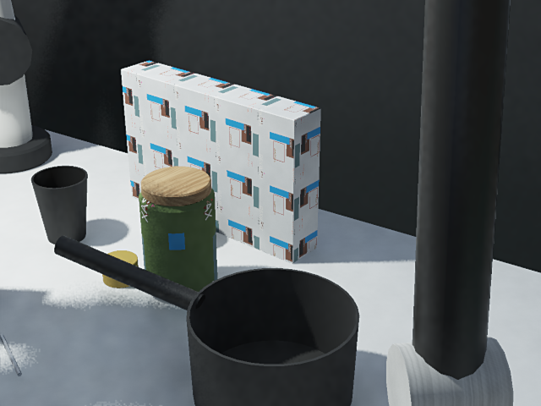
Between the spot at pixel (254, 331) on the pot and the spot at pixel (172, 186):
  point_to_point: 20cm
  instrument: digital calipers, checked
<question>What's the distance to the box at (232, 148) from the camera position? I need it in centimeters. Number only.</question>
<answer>115</answer>
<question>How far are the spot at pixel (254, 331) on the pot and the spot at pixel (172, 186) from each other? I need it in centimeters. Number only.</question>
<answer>20</answer>
